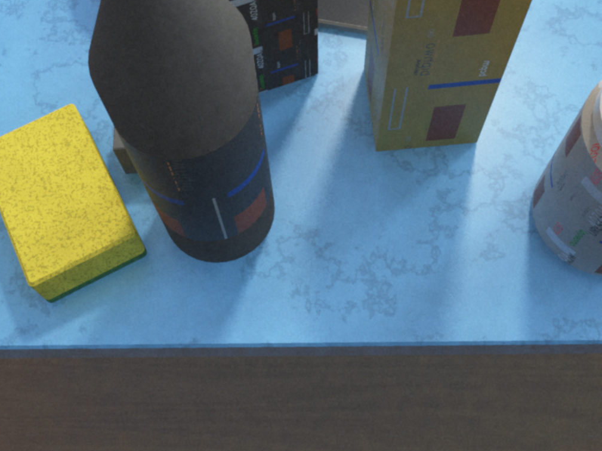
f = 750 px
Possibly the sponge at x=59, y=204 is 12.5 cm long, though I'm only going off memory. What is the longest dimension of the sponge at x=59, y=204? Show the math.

Distance from the camera ~ 50.2 cm
Edges: (20, 127), (94, 281)
Apparent size = sqrt((94 - 20)**2 + (281 - 127)**2) = 171 px
True size = distance from the camera * apparent size / focal length = 50.2 * 171 / 750 = 11.4 cm
